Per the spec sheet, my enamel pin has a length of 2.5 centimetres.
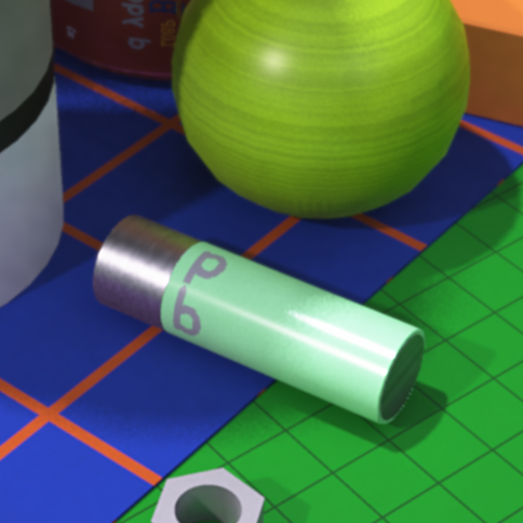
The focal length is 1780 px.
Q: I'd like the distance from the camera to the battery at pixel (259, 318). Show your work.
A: True span ≈ 7.2 cm
Opposite edges: (101, 248), (414, 382)
Apparent span = √((414 − 101)² + (382 − 248)²) = 340 px
Depth = focal length × true span / apparent span = 1780 × 7.2 / 340 = 37.7 cm
